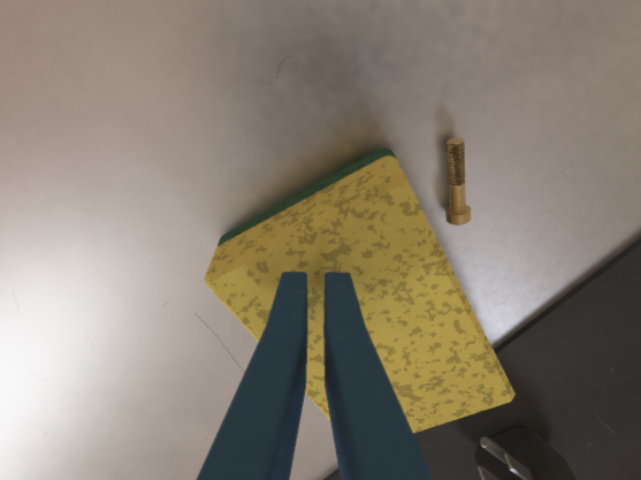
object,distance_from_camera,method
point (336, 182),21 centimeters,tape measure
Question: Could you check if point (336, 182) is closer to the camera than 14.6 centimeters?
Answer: No.

